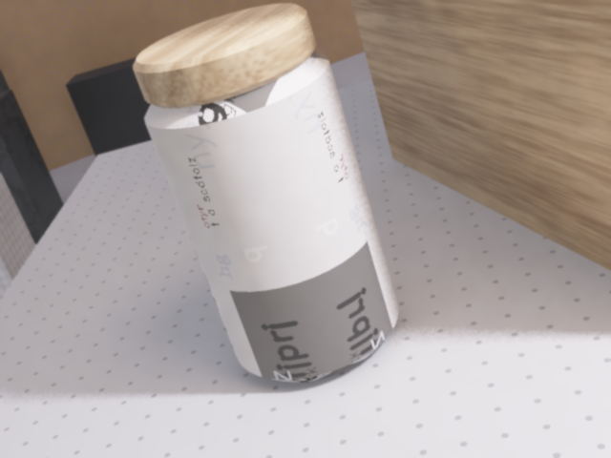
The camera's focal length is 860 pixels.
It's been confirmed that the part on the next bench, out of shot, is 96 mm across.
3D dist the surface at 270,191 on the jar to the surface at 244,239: 20 mm
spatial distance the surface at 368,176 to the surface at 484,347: 185 mm
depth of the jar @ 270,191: 276 mm
